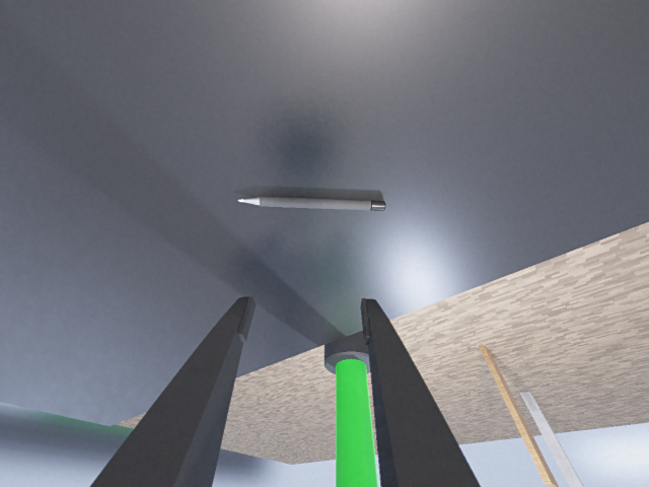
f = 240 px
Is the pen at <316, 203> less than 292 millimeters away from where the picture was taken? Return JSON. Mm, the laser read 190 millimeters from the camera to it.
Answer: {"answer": true}
